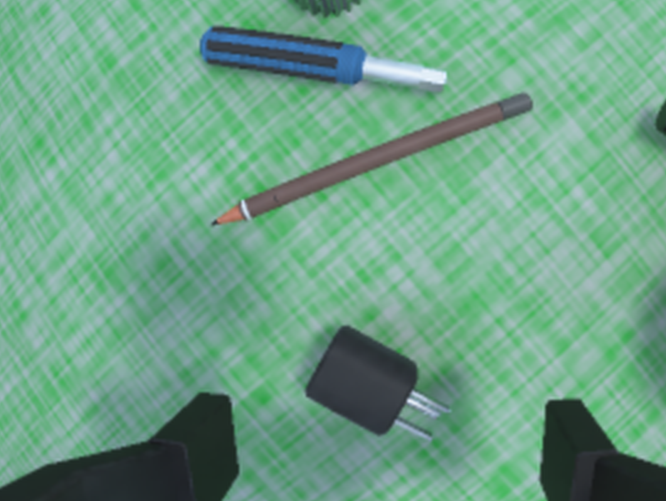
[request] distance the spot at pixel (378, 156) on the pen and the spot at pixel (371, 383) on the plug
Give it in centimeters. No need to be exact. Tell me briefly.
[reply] Around 9 centimeters, point to point.
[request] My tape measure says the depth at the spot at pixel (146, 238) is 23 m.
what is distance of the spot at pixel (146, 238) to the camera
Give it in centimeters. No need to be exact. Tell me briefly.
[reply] I think there's been a mix-up: it looks like 23 centimeters, not 23 m.
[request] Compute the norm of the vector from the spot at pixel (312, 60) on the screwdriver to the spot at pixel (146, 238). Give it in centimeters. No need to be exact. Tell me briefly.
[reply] Estimated: 10 centimeters.
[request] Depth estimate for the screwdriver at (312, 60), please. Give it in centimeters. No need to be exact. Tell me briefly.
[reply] 20 centimeters.
